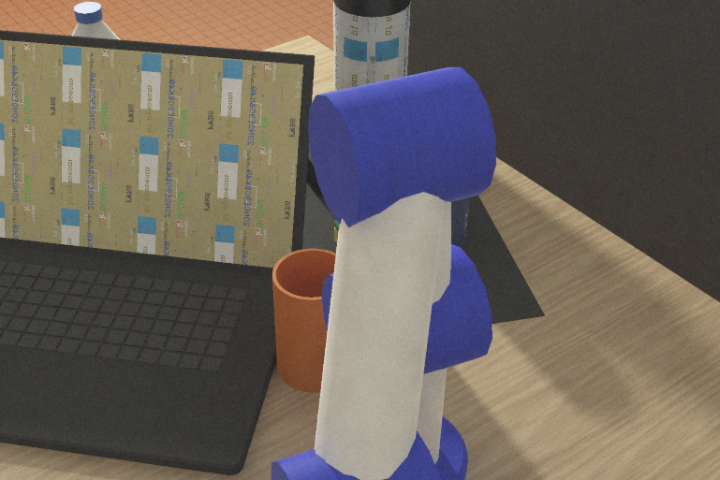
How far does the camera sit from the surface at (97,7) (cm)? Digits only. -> 110.6
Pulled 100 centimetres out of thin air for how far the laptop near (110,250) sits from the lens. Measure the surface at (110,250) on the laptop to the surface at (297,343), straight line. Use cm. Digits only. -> 26.1
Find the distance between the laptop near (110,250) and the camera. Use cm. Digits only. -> 98.9
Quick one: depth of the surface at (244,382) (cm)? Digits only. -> 86.1
